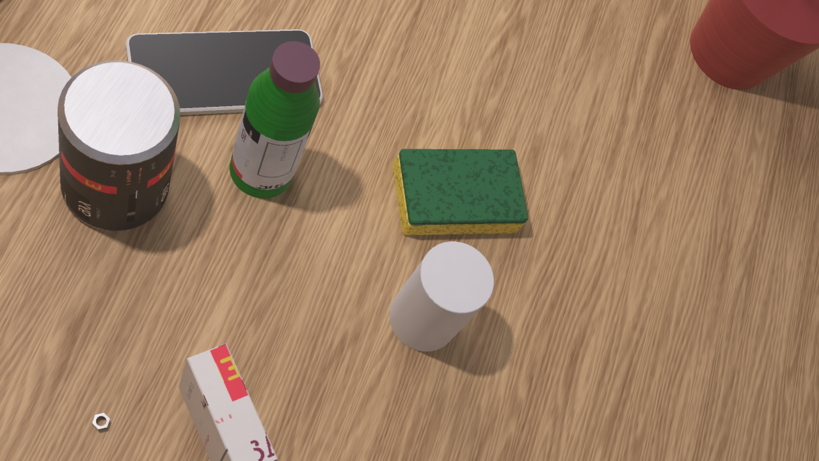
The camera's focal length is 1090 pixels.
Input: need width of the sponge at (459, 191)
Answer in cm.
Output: 6.5 cm wide.
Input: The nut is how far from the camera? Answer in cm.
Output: I'd say 69.8 cm.
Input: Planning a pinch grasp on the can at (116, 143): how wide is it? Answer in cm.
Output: Approximately 7.1 cm.
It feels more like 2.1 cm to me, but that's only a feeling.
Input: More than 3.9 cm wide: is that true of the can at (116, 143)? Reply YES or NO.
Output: YES
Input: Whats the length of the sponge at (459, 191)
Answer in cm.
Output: About 9.7 cm.
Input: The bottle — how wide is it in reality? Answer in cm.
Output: Approximately 4.5 cm.
